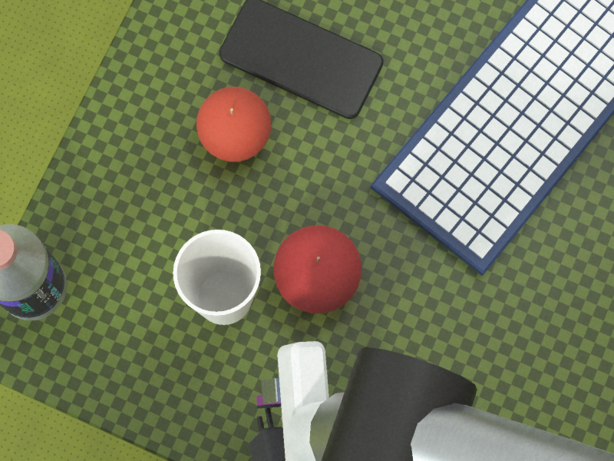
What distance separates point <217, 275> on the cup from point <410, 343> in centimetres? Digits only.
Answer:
18.4
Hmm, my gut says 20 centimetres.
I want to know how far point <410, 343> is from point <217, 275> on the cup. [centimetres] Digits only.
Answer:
18.4
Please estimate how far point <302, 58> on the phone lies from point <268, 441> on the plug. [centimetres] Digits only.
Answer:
38.2
